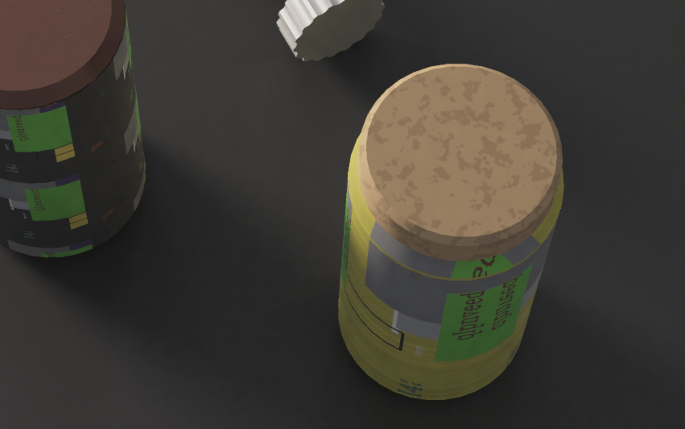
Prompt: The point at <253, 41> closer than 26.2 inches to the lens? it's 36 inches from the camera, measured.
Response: No.

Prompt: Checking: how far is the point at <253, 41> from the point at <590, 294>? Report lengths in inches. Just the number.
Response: 7.3

